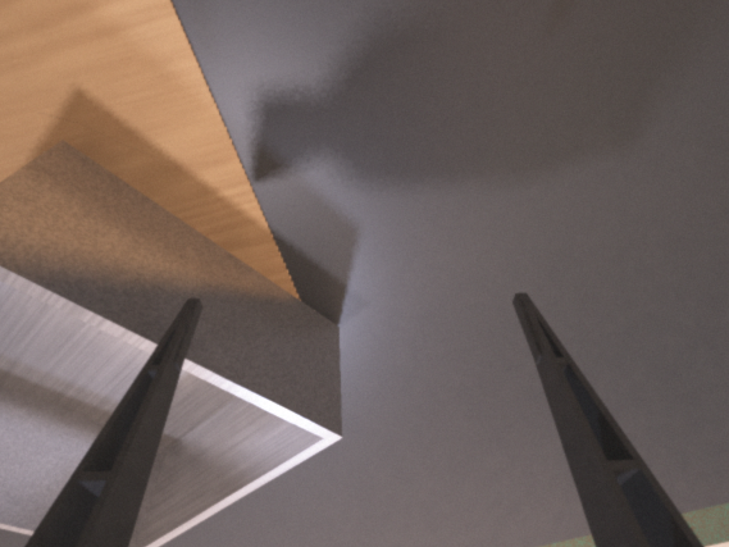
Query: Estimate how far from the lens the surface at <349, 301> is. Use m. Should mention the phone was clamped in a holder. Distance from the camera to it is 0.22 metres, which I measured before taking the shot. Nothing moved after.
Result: 0.22
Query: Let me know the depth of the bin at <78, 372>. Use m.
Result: 0.233
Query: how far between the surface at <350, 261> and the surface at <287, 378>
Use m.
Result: 0.064
